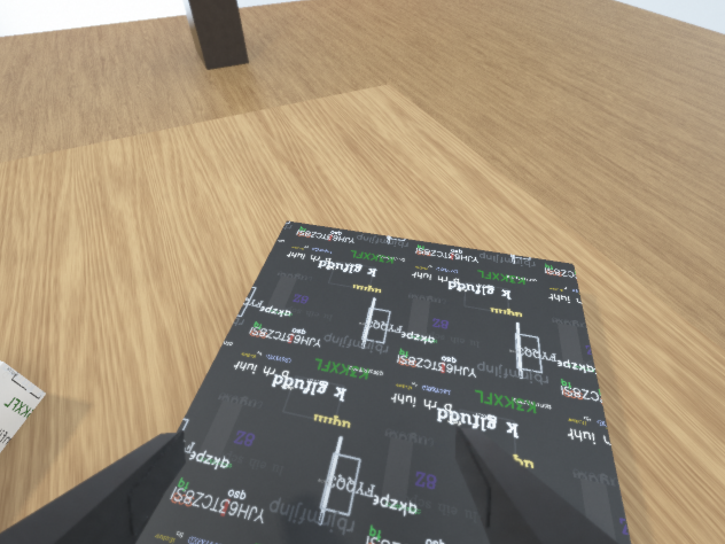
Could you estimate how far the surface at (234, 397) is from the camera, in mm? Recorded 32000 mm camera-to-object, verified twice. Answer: I think there's been a mix-up: it looks like 165 mm, not 32000 mm.
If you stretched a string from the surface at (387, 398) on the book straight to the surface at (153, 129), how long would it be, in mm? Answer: 2546 mm
